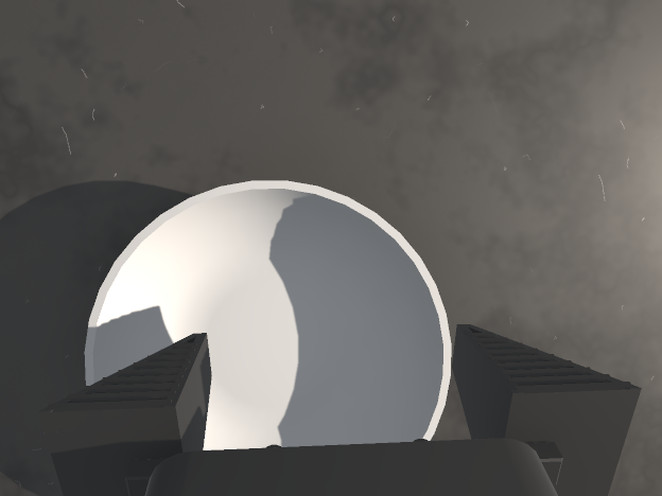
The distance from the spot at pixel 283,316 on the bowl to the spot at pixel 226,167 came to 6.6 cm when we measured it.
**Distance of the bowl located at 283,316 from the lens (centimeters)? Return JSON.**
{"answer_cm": 23.3}

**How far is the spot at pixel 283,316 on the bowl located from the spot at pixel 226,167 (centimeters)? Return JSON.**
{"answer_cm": 6.6}

